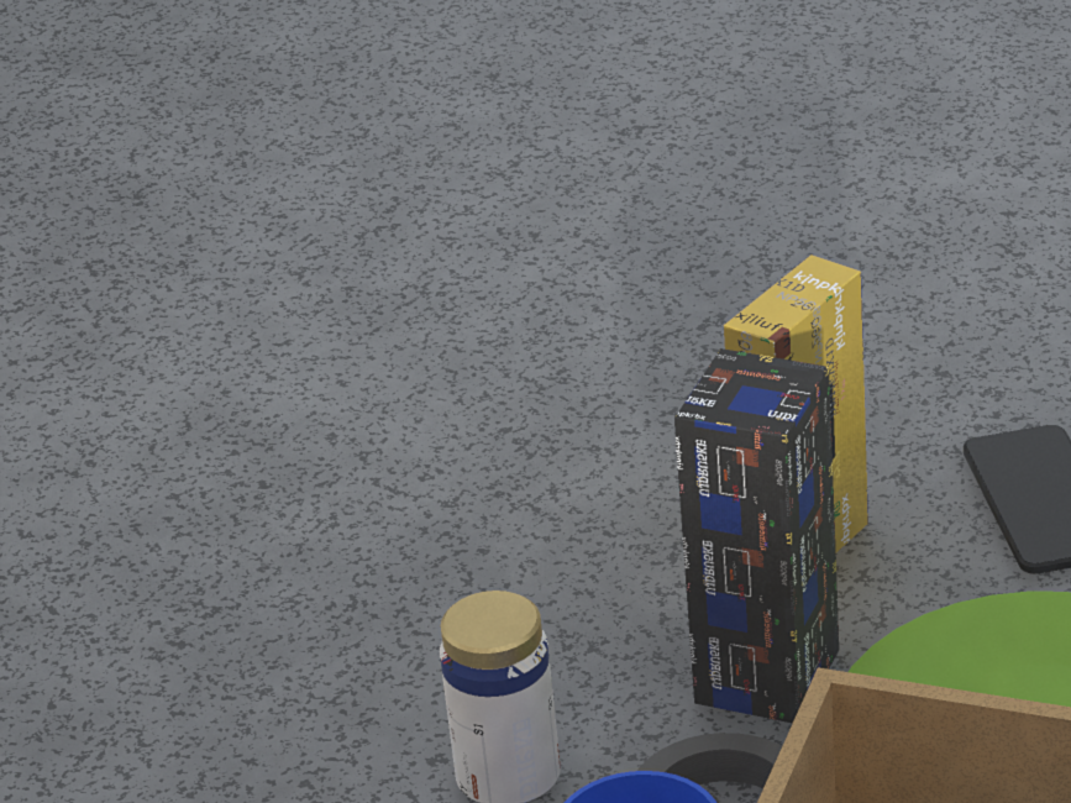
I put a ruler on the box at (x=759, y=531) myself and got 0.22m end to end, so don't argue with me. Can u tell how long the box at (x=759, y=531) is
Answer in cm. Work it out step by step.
Physical size ~ 22.0 cm (your figure)
There's nothing to calculate: the length is 22.0 cm.
